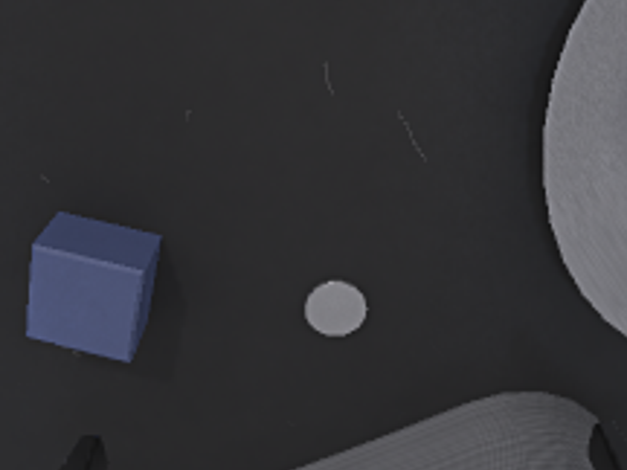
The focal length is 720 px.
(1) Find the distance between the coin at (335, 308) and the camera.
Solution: 21.4cm
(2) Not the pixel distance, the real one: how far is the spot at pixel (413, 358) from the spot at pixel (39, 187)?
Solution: 12.6cm
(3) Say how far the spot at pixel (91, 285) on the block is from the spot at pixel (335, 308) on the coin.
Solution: 7.2cm
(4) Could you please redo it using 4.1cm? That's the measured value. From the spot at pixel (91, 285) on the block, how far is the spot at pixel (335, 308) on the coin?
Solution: 4.1cm
